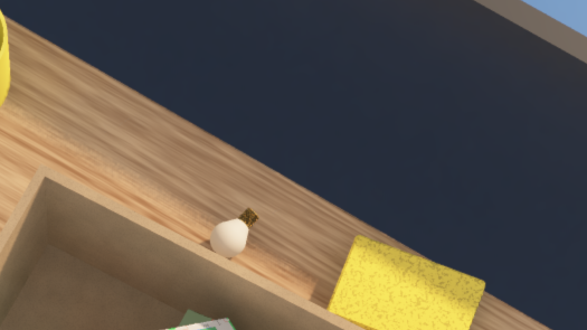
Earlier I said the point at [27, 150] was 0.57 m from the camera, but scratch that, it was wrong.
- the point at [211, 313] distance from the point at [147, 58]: 0.56 m
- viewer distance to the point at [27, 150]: 3.3 m
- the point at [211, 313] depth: 3.22 m
